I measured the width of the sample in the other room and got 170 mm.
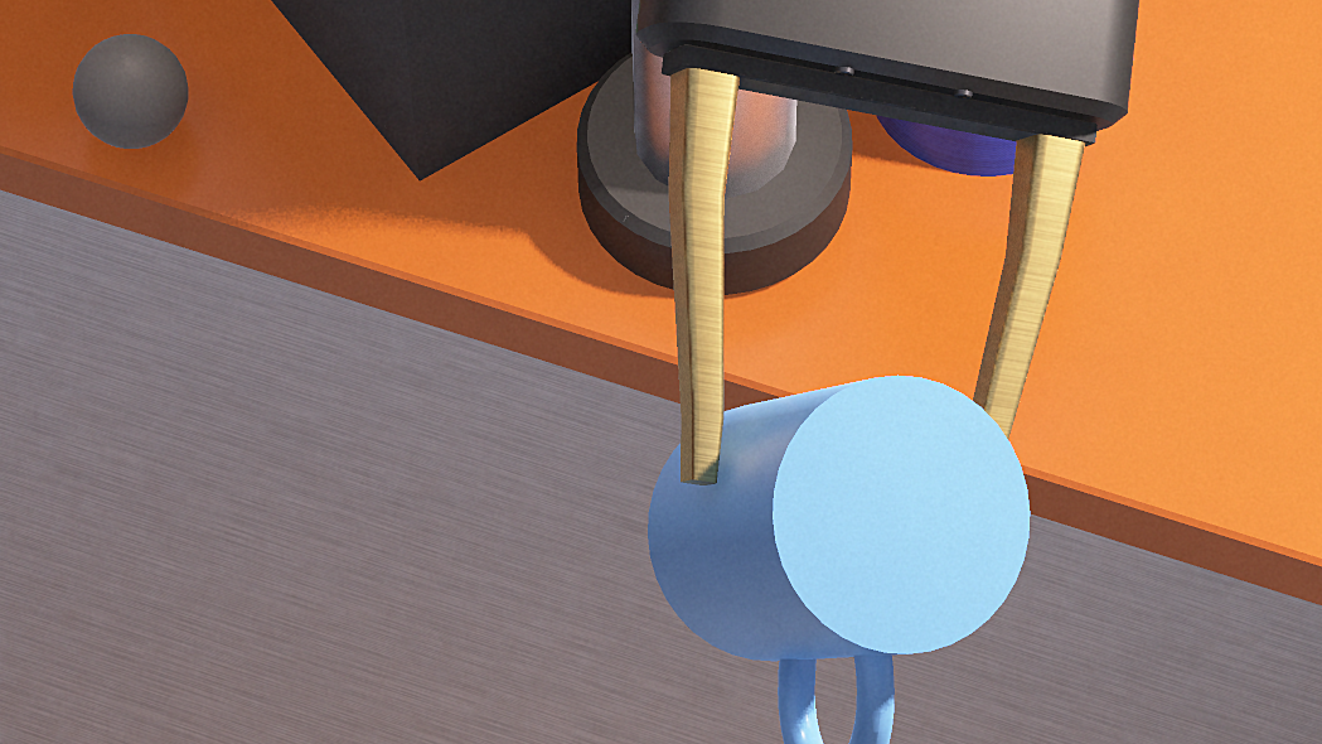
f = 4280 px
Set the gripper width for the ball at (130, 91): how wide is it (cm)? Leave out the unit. 4.2
